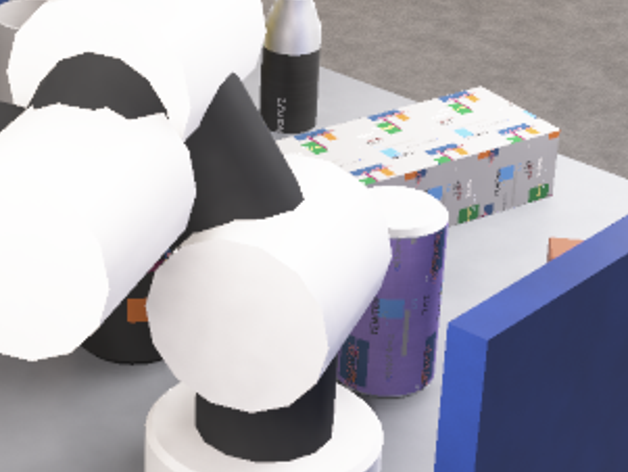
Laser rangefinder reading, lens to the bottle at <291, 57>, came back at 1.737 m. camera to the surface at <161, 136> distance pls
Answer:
1.189 m
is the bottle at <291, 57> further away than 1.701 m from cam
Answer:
yep
